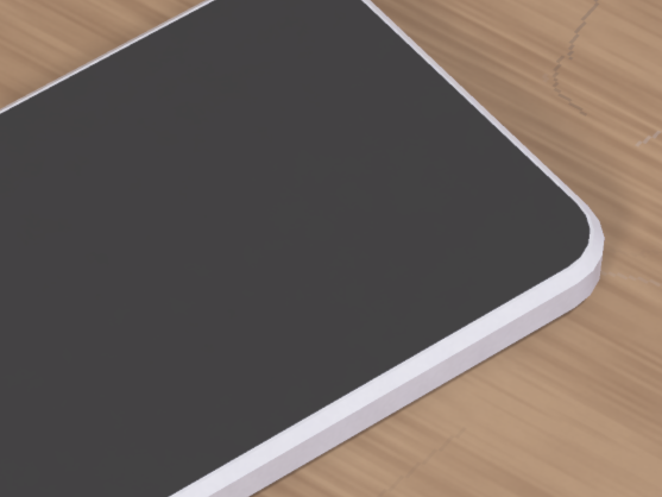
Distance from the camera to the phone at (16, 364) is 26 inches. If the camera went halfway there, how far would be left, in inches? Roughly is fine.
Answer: 13 inches
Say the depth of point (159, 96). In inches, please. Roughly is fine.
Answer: 27 inches
